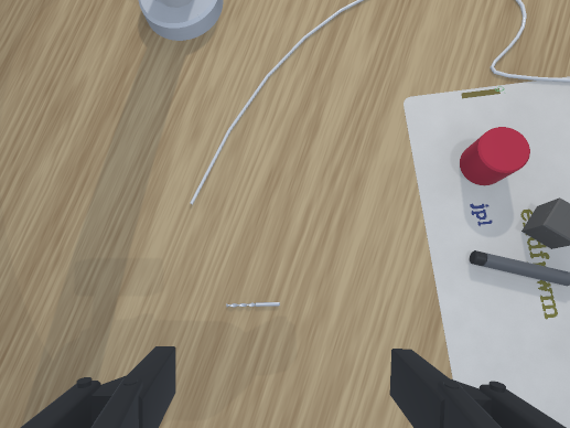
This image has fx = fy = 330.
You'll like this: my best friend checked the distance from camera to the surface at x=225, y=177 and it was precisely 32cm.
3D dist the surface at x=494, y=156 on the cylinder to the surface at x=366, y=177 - 10cm
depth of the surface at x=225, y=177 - 32cm
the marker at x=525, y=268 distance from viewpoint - 28cm
